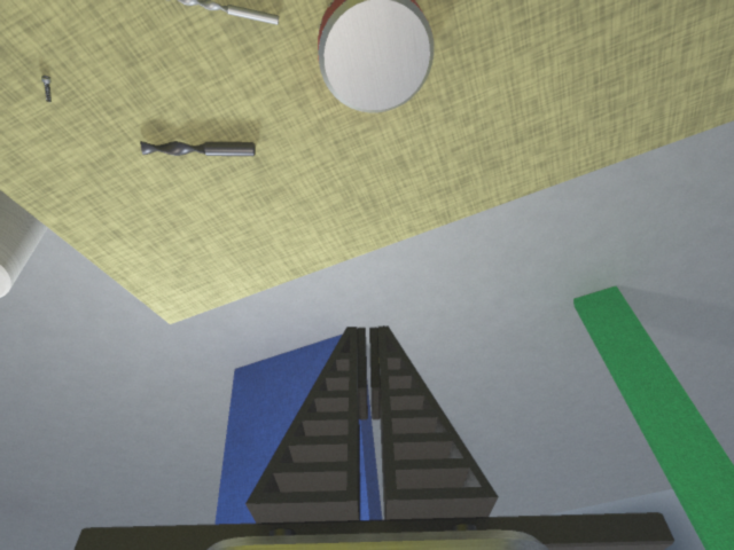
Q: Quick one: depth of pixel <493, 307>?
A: Around 171.1 centimetres
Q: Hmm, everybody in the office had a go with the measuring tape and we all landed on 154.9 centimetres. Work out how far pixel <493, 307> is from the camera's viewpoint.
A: 154.9 centimetres
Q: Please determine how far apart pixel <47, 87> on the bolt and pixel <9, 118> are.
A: Around 4.6 centimetres
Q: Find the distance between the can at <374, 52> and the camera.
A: Around 29 centimetres
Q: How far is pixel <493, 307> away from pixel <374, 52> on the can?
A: Around 135.7 centimetres
